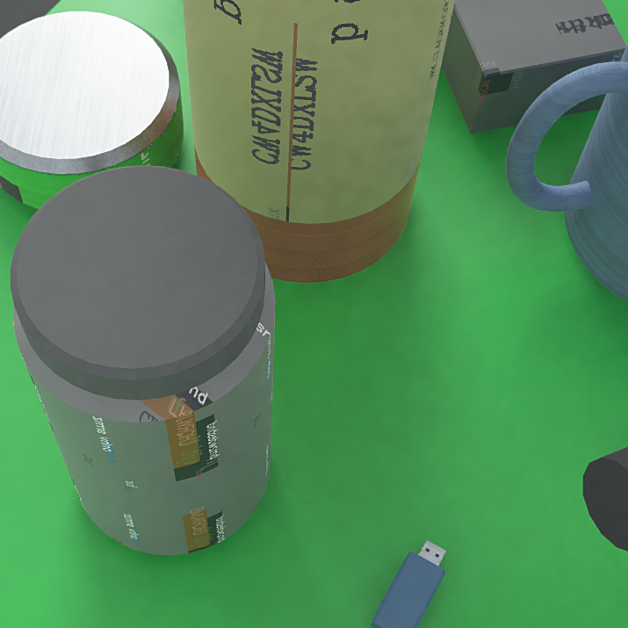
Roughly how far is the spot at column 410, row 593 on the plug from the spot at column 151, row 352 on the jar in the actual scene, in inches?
roughly 5.9 inches
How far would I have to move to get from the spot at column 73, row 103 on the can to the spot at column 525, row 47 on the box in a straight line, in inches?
roughly 7.2 inches
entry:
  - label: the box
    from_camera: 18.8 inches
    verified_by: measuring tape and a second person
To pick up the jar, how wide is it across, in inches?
roughly 2.8 inches
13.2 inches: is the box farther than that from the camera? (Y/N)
Y
